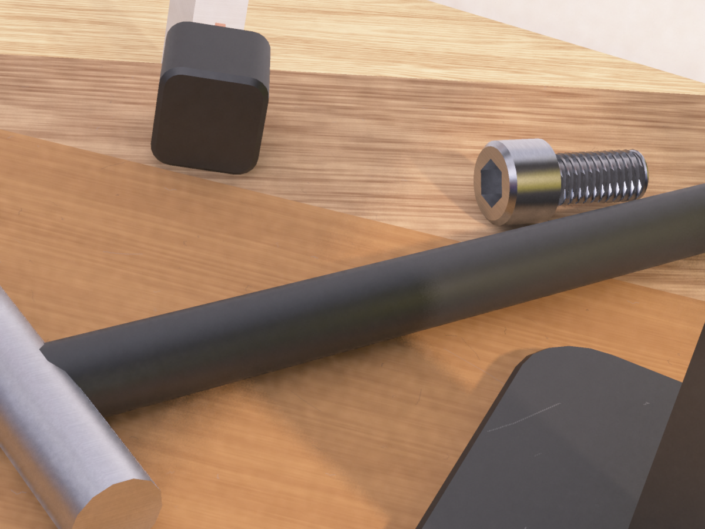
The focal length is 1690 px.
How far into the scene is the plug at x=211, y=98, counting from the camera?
59.6 centimetres.

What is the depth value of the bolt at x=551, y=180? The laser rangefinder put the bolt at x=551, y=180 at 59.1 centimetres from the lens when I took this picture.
Based on your figure, 59.1 centimetres.

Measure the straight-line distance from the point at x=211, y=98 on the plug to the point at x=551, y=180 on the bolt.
It comes to 12.1 centimetres.

